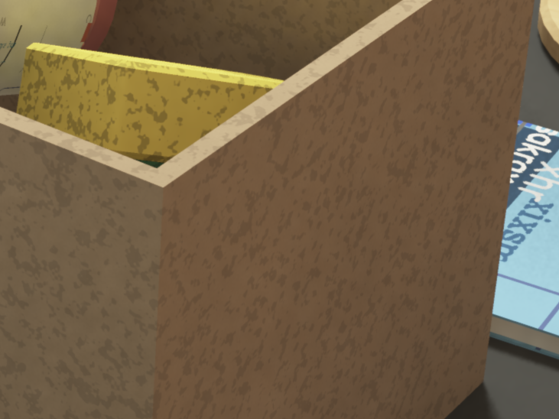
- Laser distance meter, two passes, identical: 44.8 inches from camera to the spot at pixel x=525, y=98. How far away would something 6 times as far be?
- 268.8 inches
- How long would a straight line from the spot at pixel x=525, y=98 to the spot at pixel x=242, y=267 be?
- ~17.1 inches
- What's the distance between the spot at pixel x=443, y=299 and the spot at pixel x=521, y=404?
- ~3 inches
